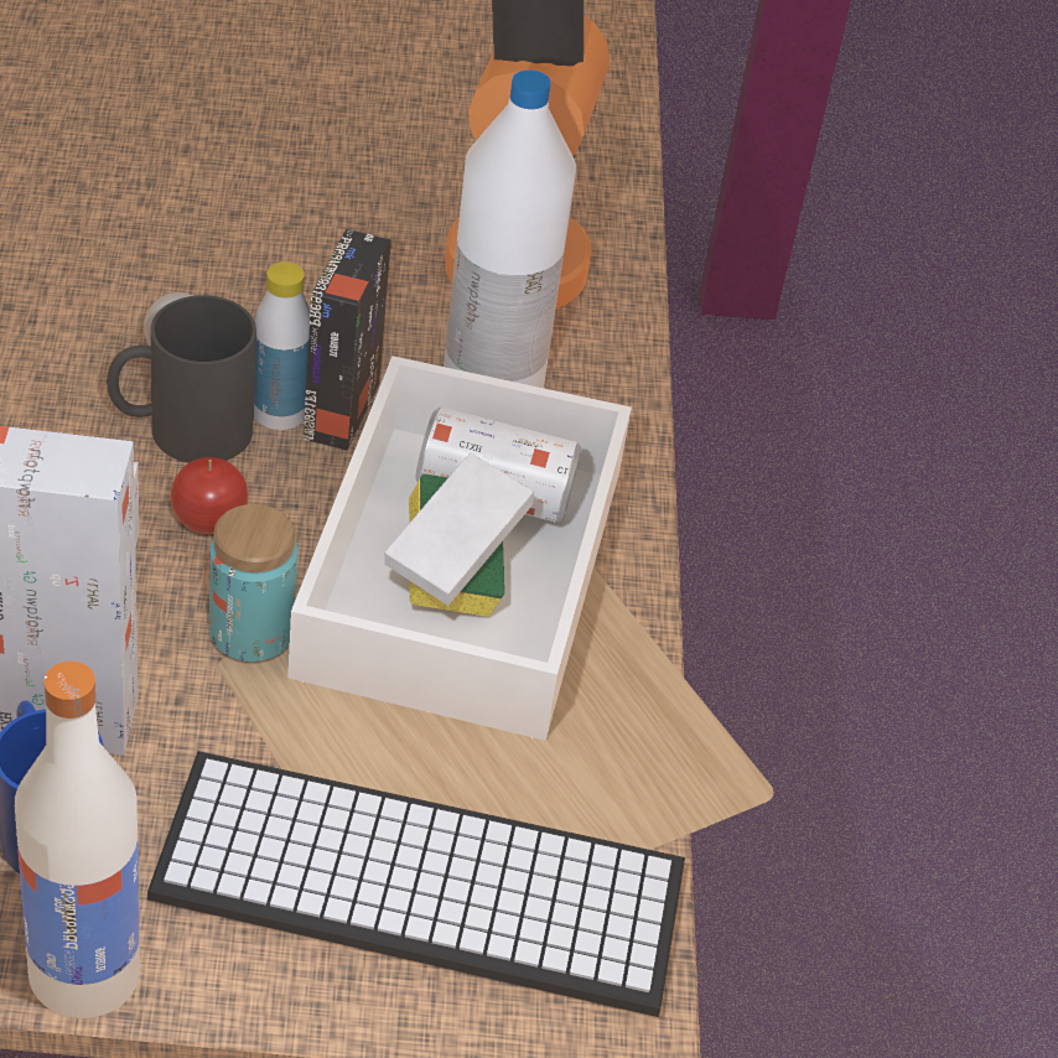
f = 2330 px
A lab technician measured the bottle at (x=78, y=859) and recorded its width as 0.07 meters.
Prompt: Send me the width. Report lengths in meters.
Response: 0.07 meters

